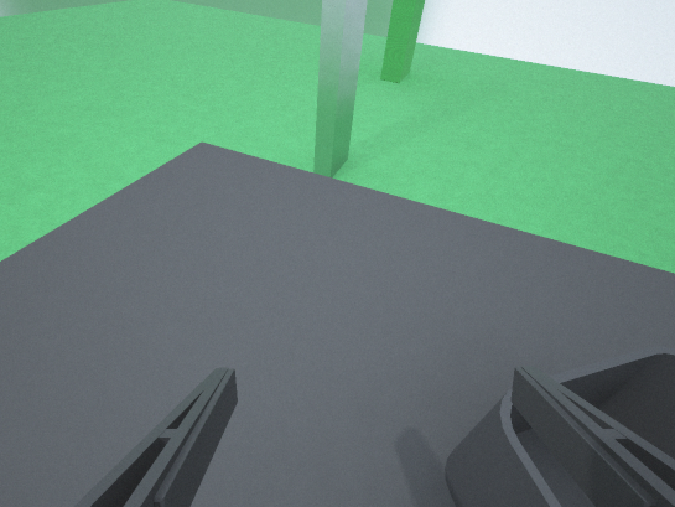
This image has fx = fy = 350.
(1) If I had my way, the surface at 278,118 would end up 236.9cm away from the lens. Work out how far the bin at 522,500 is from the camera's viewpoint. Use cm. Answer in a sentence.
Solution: The bin at 522,500 is at a depth of 11.8cm.
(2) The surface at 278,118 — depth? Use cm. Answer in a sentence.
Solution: The range from the camera to the surface at 278,118 is 208.2cm.
